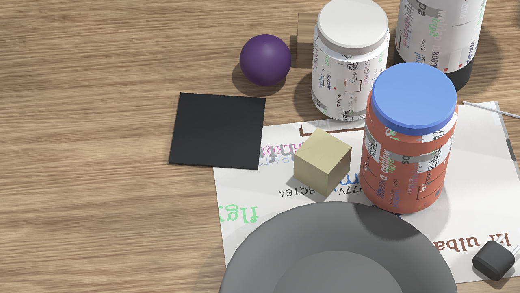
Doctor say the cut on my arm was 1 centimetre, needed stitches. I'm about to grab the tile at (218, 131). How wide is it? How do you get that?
Distance from the camera ≈ 124.8 cm
Edges: (174, 128), (261, 134)
Span in the image = √((261 - 174)² + (134 - 128)²) = 87 px
Focal length ≈ 1170 px
Actual span = distance from the camera · span in the image / focal length = 124.8 · 87 / 1170 = 9.3 cm
